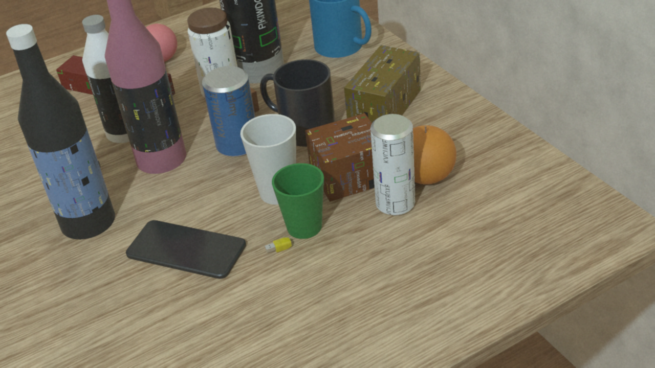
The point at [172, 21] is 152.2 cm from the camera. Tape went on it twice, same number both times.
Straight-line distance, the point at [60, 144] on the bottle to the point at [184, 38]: 51.2 cm.
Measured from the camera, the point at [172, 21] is 152.2 cm away.
